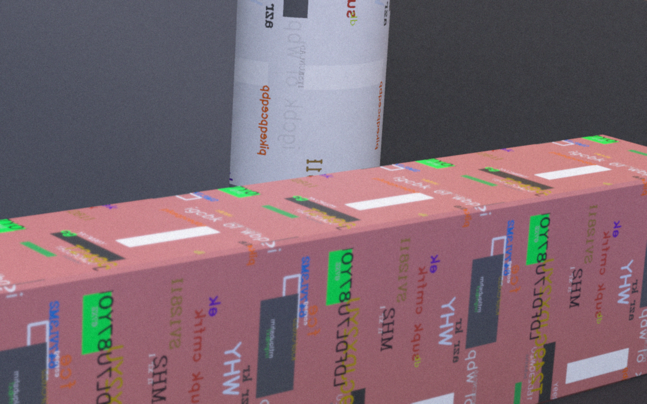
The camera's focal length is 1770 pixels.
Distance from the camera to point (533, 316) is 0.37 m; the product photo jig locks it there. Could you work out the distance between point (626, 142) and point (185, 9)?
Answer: 0.124 m
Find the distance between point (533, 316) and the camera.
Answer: 0.37 m
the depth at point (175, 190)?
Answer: 0.48 m
